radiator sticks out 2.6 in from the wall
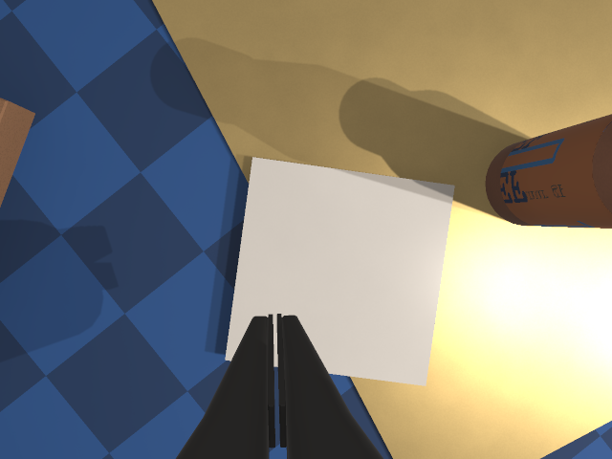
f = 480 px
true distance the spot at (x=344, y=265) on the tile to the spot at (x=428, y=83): 4 in.
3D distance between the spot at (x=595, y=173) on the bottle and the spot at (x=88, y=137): 8 in.
